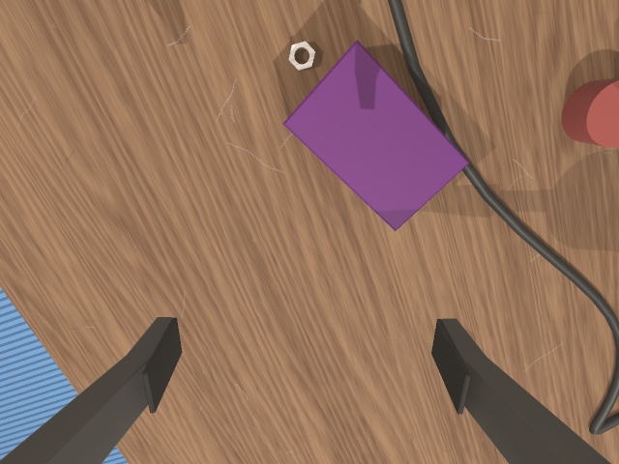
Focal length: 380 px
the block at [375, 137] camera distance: 182 millimeters
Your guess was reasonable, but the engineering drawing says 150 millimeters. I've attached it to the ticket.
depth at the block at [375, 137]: 150 millimeters
